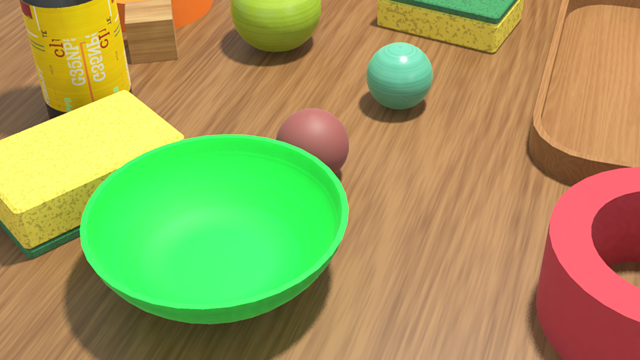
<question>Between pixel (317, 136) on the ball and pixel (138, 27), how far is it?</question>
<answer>19.2cm</answer>
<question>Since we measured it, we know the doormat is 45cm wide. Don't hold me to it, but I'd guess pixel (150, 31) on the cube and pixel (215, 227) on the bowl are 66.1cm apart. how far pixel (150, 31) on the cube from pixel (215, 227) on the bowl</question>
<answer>19.6cm</answer>
